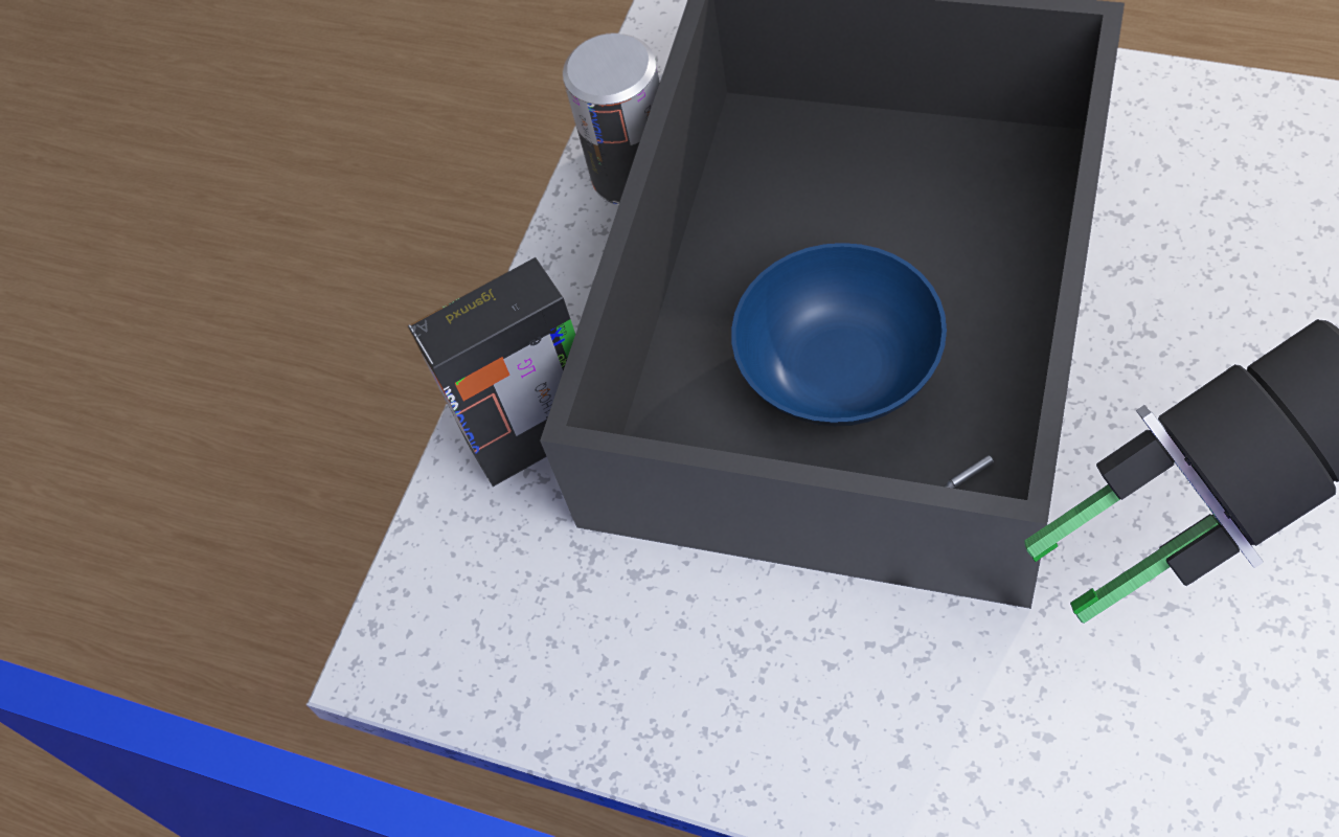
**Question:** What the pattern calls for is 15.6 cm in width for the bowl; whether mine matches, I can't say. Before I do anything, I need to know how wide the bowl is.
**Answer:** ~13.7 cm.

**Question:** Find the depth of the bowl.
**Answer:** ~104.6 cm.

